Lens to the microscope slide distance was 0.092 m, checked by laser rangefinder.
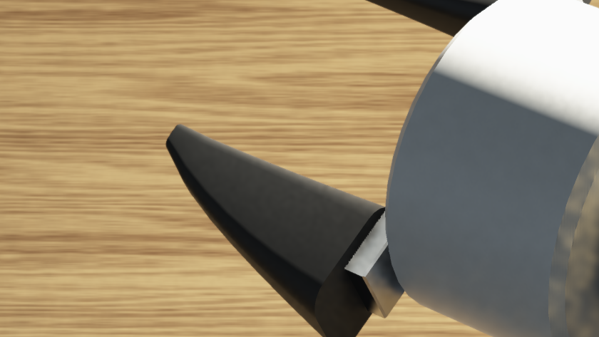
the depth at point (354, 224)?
around 0.704 m

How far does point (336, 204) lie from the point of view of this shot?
around 0.71 m

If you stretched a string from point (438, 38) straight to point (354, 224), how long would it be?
around 0.542 m

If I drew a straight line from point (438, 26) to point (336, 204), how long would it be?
around 0.062 m

